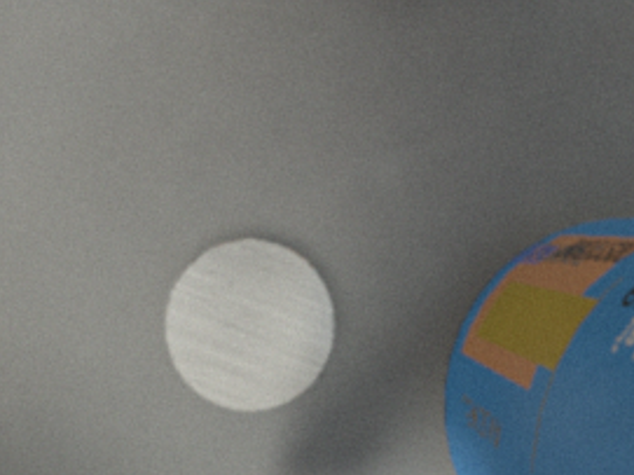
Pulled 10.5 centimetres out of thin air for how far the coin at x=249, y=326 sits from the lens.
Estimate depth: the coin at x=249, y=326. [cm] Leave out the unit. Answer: 14.3
